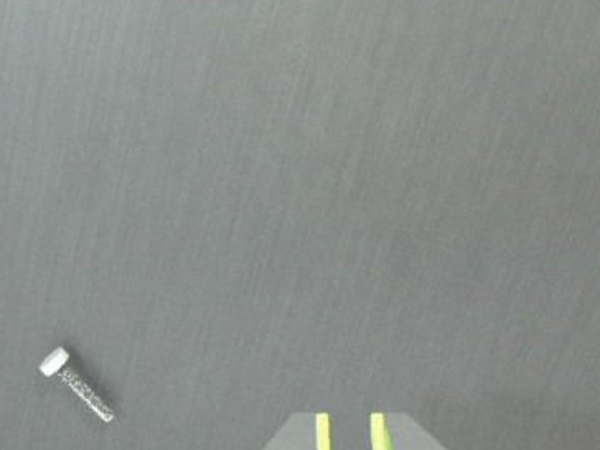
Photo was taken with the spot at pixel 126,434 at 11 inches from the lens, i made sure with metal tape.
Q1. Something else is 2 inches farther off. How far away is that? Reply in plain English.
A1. It works out to 13 inches.

